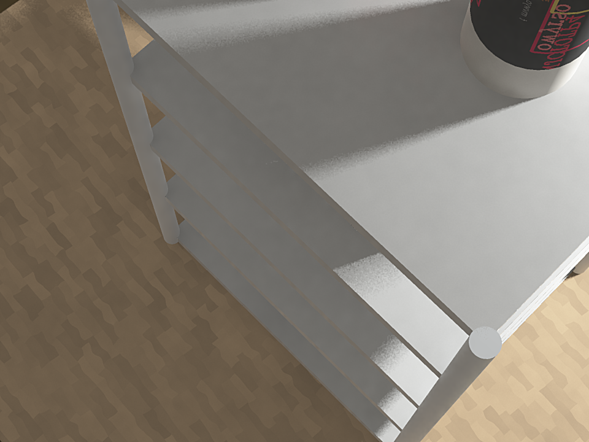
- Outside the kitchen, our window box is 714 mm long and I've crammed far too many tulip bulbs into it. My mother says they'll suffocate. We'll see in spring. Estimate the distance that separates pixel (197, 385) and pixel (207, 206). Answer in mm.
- 211 mm.
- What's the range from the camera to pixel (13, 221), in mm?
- 1257 mm.
